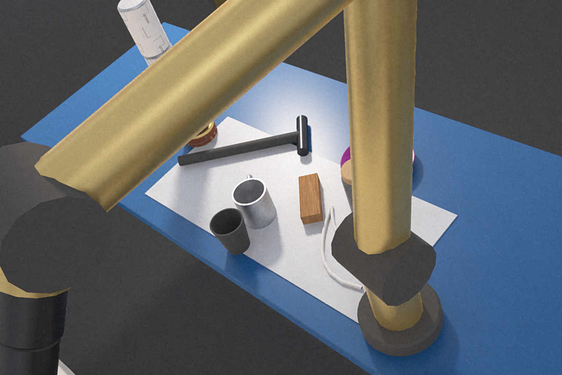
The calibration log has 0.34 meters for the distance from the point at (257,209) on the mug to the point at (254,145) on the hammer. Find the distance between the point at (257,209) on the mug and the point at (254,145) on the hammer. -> 0.34 meters
